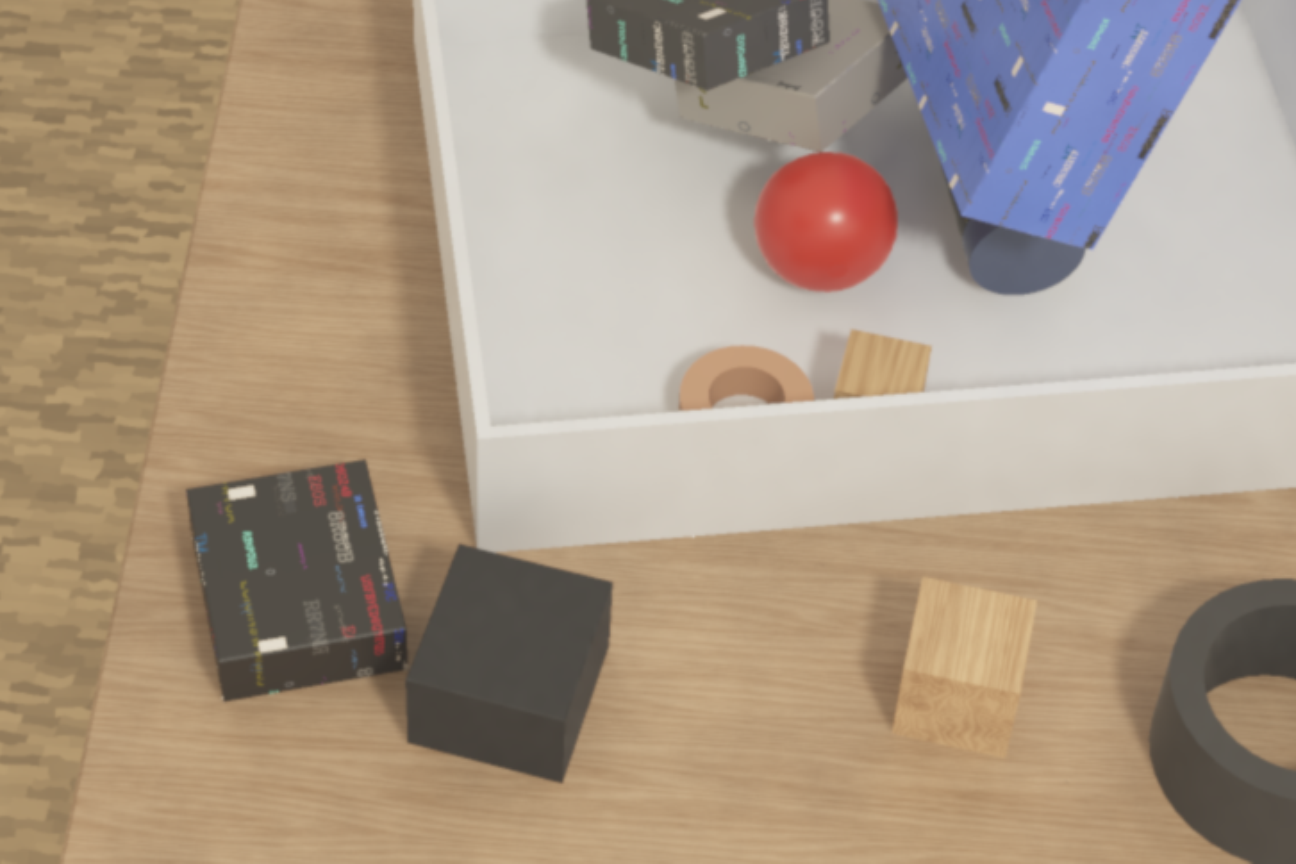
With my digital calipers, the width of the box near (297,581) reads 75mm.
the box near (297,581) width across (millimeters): 75
